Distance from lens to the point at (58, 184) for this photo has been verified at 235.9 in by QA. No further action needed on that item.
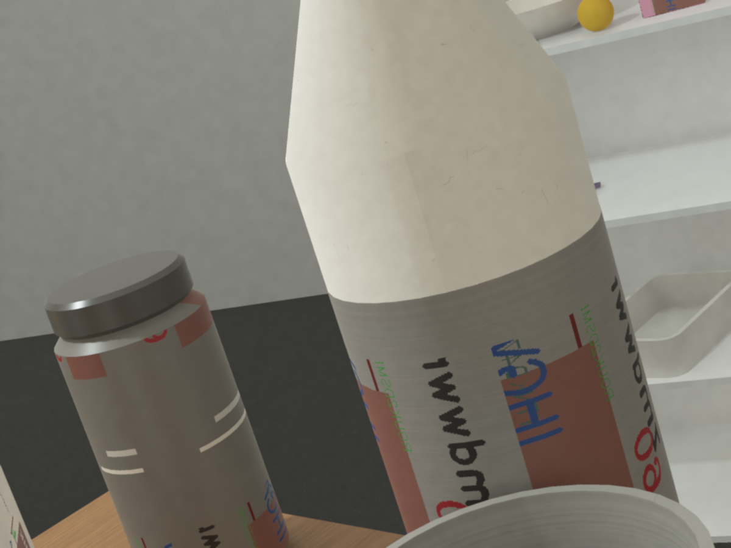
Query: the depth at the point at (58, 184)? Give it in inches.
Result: 235.9 in.
